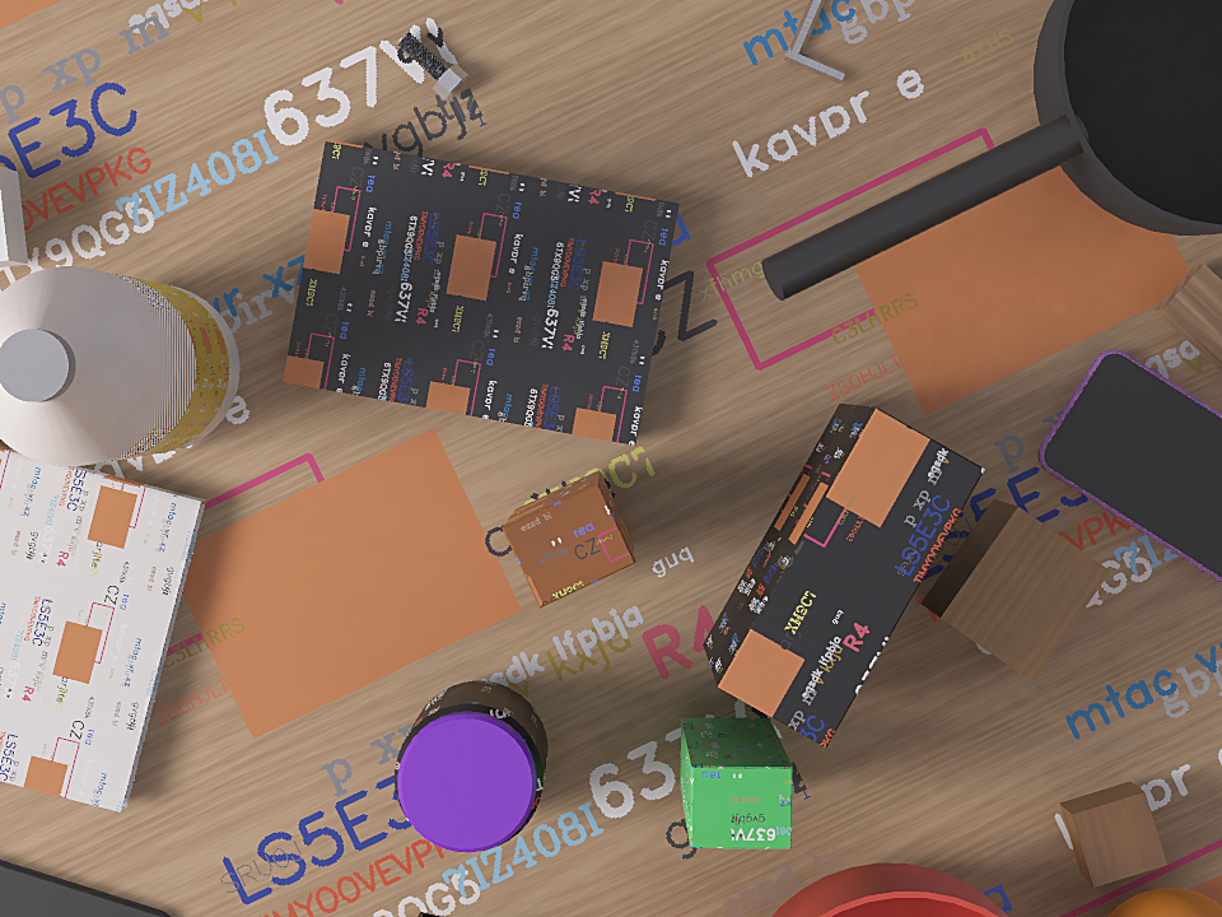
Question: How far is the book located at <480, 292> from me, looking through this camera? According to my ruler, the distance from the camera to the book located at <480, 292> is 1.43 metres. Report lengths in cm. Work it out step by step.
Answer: Depth: about 143.0 cm (your figure)
So the depth is 143.0 cm.
